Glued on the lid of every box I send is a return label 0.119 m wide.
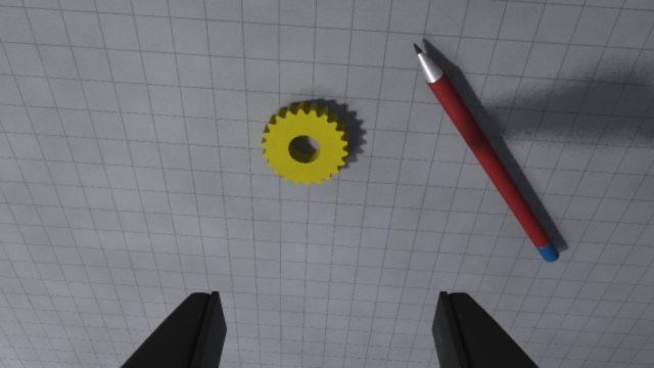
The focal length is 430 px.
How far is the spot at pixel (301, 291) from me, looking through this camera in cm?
26.3cm
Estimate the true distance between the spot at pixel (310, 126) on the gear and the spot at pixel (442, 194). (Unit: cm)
7.8cm
